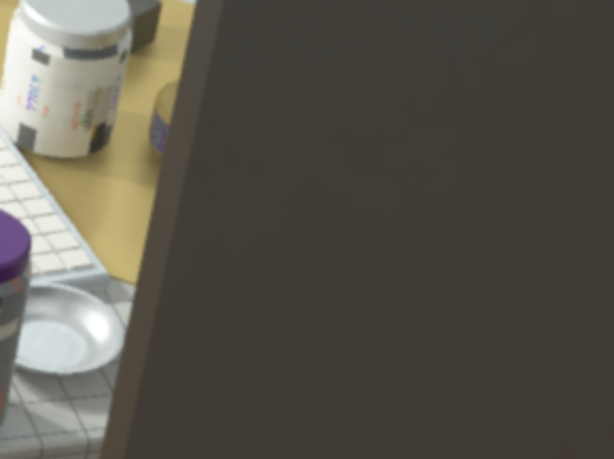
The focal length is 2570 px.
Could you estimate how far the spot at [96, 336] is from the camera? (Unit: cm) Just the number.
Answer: 157.7
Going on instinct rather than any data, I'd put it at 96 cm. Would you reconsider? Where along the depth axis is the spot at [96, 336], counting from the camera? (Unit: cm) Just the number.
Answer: 157.7
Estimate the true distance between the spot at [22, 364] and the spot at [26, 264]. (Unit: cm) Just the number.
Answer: 11.1
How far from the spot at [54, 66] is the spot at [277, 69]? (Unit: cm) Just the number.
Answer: 81.6
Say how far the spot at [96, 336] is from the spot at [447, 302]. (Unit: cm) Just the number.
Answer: 61.2
